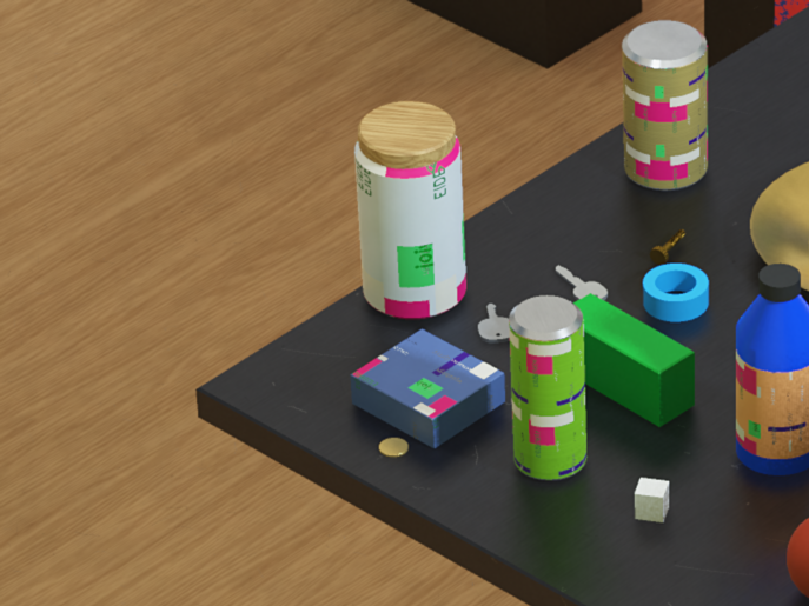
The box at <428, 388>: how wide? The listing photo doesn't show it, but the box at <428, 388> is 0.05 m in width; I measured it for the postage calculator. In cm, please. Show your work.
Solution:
Physical size = 5.0 cm (given)
No estimate is needed, so the answer is 5.0 cm.
